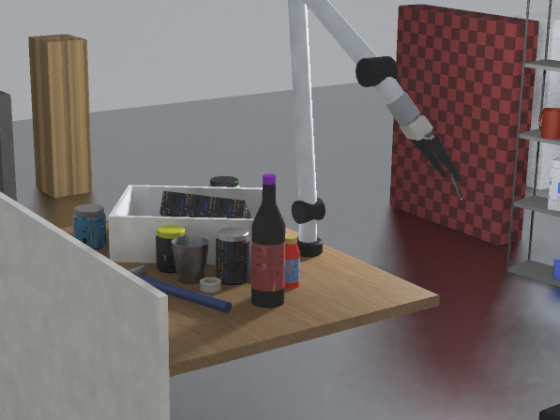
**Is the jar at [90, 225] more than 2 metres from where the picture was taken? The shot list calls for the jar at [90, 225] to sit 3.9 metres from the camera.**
yep

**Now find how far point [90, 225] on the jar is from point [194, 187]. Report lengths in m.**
It's about 0.33 metres.

